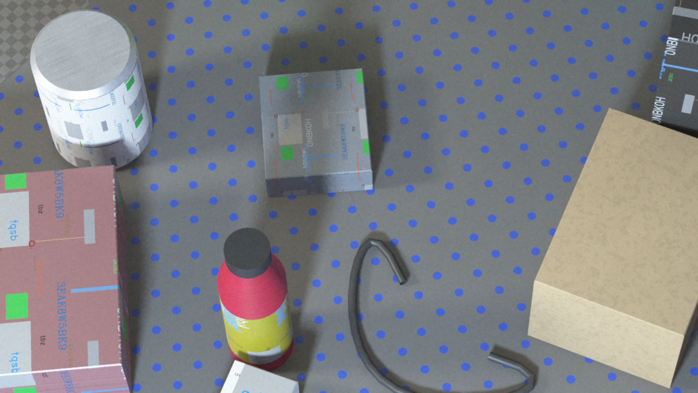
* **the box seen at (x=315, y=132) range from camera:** 1.5 m.
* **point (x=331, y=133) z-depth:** 1.5 m.
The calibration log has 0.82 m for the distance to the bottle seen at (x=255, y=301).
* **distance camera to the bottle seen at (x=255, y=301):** 0.82 m.
